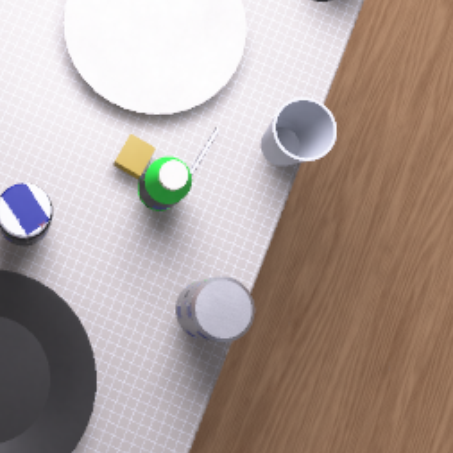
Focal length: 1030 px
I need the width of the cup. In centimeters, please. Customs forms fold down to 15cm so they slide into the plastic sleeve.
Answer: 8cm
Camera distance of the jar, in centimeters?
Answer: 108cm
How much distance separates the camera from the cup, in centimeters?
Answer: 121cm
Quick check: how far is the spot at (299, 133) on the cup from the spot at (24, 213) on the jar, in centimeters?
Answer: 35cm
